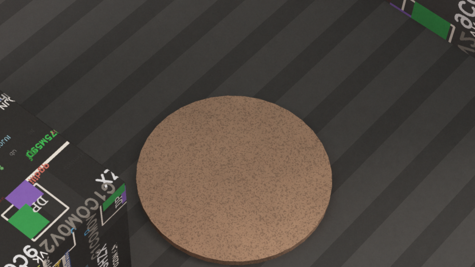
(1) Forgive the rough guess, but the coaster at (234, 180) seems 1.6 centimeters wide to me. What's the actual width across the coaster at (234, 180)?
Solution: 10.3 centimeters
